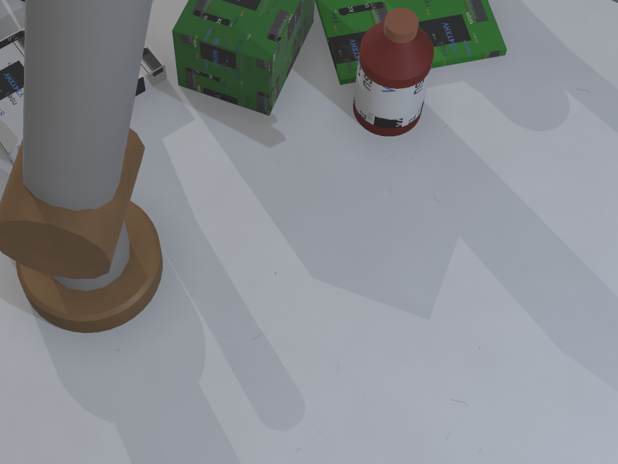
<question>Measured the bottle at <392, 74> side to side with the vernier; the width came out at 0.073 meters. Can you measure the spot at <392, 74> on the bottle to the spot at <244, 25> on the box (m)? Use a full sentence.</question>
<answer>The segment joining the spot at <392, 74> on the bottle and the spot at <244, 25> on the box has a length of 0.164 meters.</answer>
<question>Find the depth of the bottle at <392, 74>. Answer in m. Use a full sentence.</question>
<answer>In camera coordinates, the bottle at <392, 74> has a depth of 1.157 meters.</answer>
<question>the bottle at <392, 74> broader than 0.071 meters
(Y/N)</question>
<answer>Y</answer>
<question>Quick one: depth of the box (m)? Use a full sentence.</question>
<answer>Measured from the camera, the box is 1.2 meters away.</answer>
